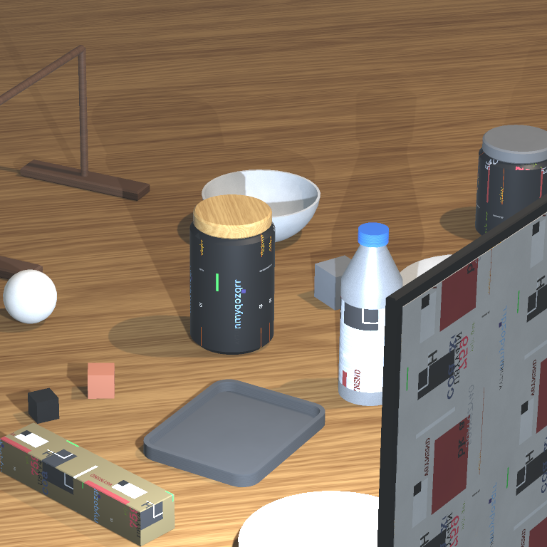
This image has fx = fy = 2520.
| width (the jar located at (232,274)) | 0.09m. |
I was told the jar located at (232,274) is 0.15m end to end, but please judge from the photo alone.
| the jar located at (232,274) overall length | 0.16m. |
